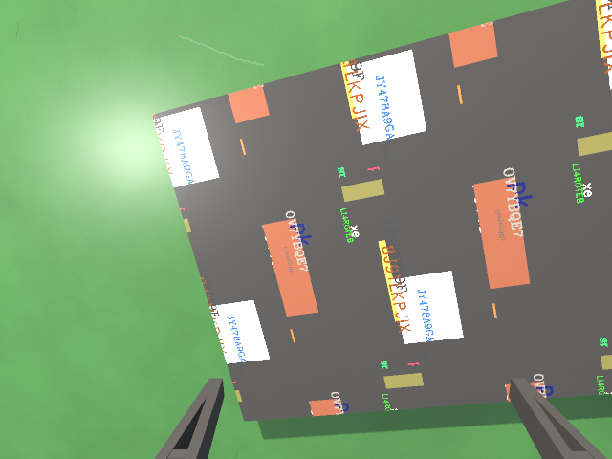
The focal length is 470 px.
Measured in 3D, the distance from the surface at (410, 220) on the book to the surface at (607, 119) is 8 centimeters.
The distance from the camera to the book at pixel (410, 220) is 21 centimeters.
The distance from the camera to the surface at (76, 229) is 27 centimeters.
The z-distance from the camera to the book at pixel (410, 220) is 21 centimeters.
